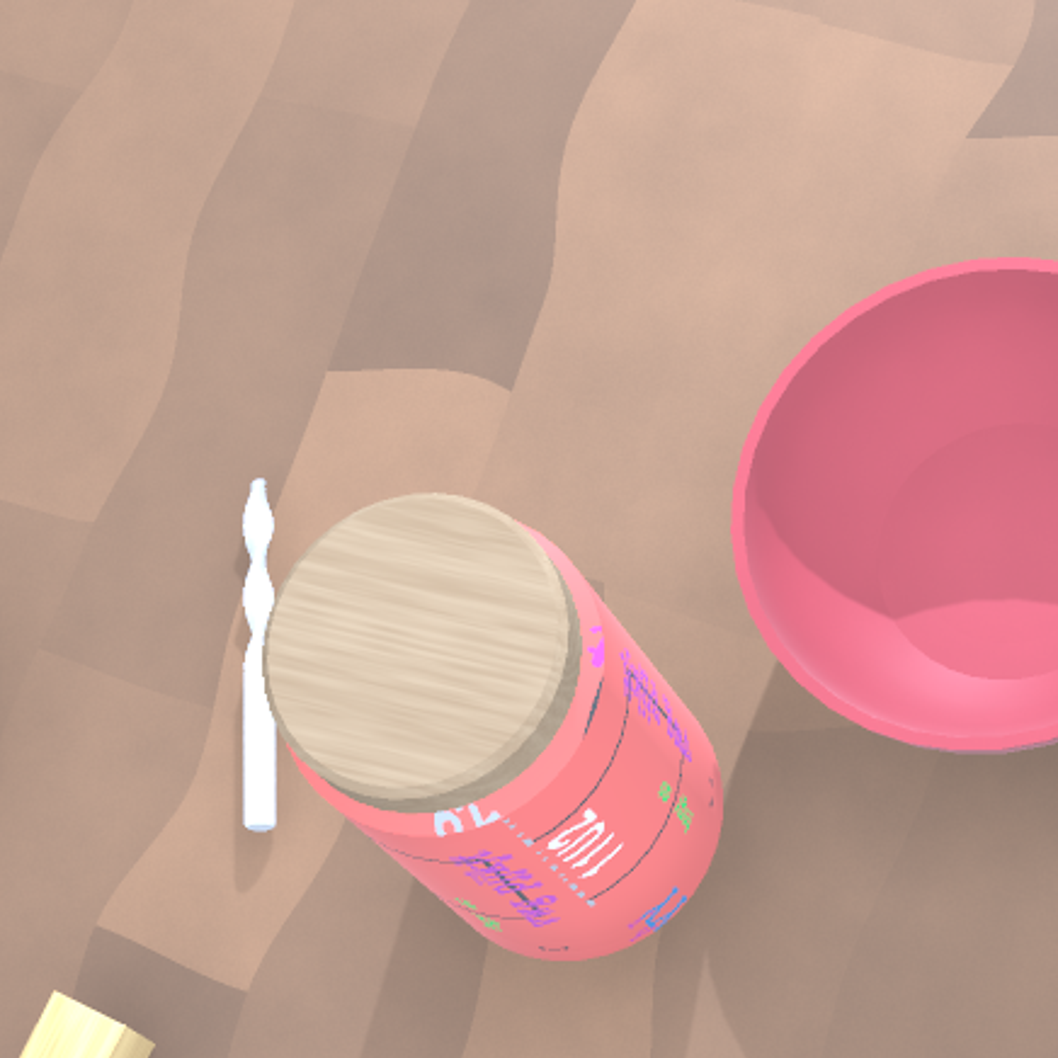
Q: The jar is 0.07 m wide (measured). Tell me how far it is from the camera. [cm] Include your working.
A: Real size: about 7.0 cm (given)
Edges: (380, 842), (609, 613)
Size in the image = sqrt((609 - 380)^2 + (842 - 613)^2) = 324 px
Focal length: about 4000 px
Distance = focal length * real size / size in the image = 4000 * 7.0 / 324 = 86.4 cm
